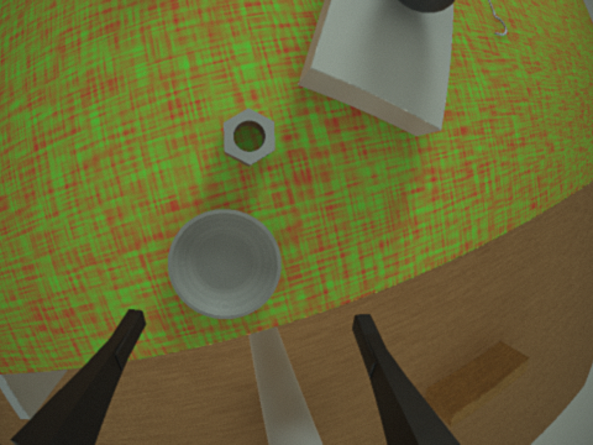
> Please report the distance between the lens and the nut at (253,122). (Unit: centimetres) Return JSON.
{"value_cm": 21.8}
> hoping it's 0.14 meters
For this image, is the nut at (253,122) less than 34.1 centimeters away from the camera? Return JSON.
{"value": true}
